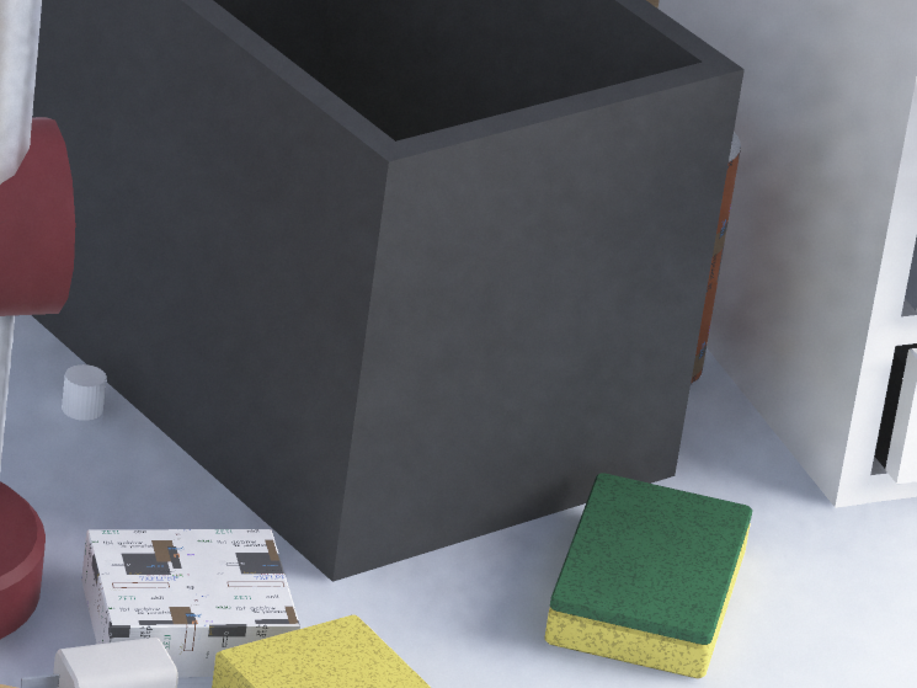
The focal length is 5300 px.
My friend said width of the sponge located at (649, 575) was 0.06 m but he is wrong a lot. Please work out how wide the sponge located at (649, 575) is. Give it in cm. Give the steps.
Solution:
Distance ≈ 238.4 cm
Endpoints: (566, 556), (731, 594)
Span in pixels = √((731 - 566)² + (594 - 556)²) = 169 px
Physical span = distance × span in pixels / focal length = 238.4 × 169 / 5300 = 7.6 cm
